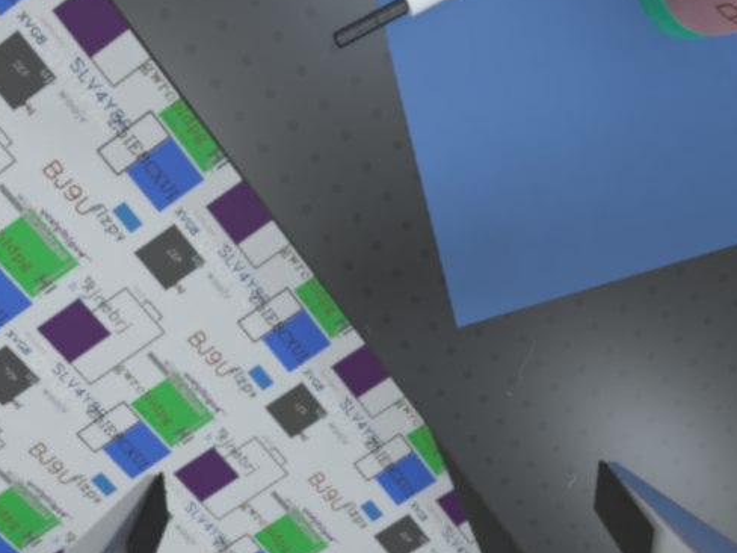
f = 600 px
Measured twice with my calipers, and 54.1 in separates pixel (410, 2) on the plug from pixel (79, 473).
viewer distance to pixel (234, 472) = 53.7 in
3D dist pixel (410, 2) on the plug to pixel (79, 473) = 54.1 in
